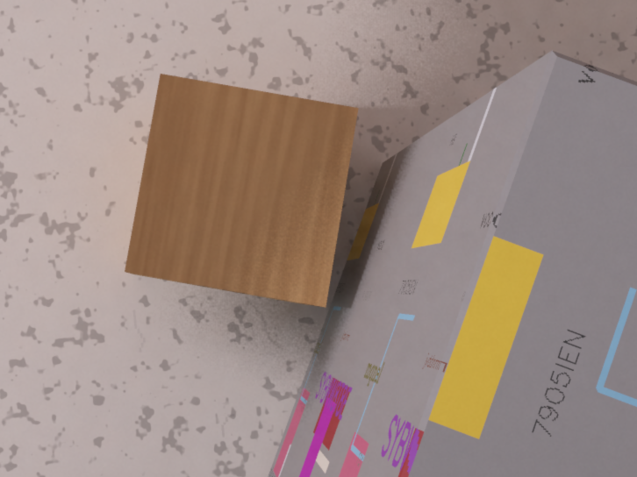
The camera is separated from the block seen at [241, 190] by 0.27 m.
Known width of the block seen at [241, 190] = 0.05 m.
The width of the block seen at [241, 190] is 0.05 m.
